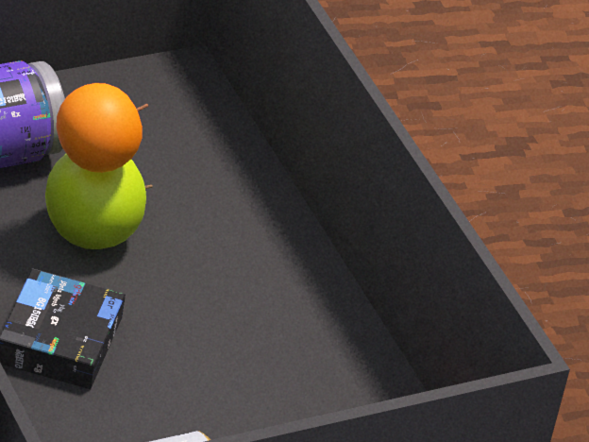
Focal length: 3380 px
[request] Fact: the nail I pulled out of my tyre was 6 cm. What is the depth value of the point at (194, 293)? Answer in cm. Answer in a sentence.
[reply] It's 267 cm away.
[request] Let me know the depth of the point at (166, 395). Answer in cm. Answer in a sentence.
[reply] I'd estimate 259 cm.
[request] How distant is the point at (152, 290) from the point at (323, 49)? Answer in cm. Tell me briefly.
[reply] Close to 23 cm.
